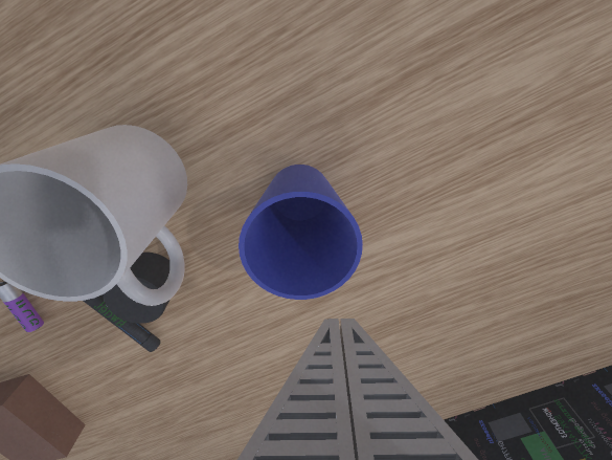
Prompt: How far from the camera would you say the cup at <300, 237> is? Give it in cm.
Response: 24.8 cm

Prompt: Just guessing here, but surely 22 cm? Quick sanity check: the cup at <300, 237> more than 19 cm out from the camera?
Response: yes

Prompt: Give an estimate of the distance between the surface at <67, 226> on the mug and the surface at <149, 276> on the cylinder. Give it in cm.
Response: 6.3 cm

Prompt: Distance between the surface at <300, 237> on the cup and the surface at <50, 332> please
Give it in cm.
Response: 26.6 cm

